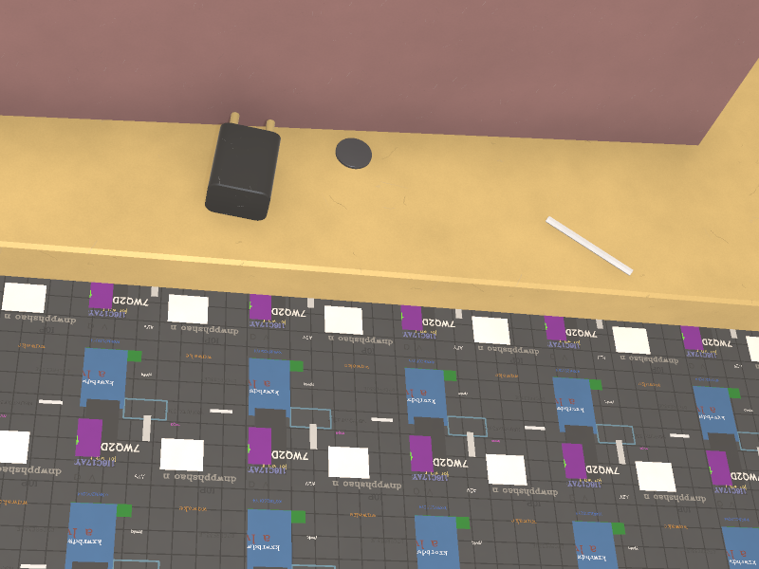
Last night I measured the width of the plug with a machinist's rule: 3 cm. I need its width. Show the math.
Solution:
True span ~ 3.0 cm (given)
So the width is 3.0 cm.
